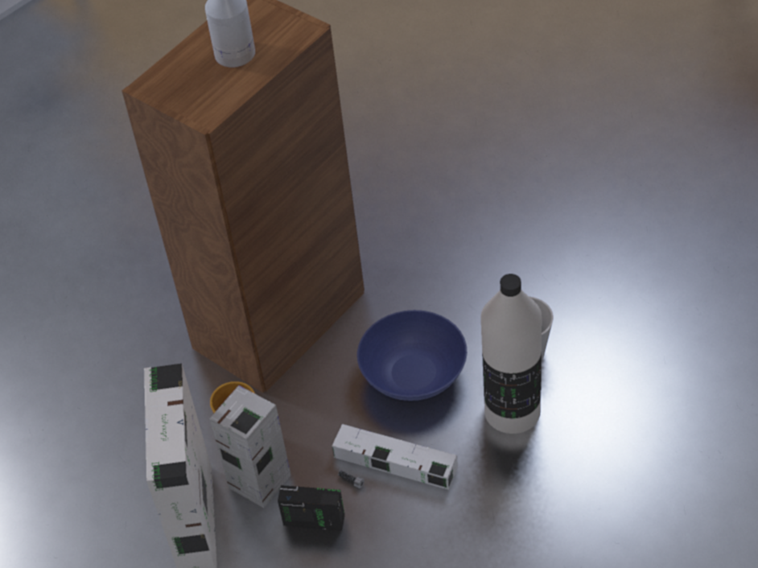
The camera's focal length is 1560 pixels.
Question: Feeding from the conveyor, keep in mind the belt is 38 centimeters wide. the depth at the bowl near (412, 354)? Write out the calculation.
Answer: Actual size ≈ 17.3 cm
Opposite edges: (357, 355), (466, 355)
Apparent size = 466 − 357 = 109 px
Depth = focal length × actual size ÷ apparent size = 1560 × 17.3 ÷ 109 = 247.6 cm
